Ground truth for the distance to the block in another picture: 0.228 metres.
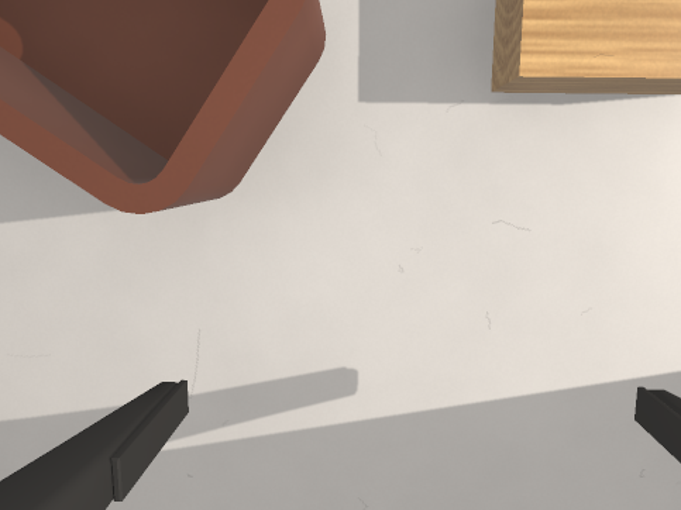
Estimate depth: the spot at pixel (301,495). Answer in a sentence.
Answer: Along the camera's viewing axis, the spot at pixel (301,495) is 0.199 metres out.
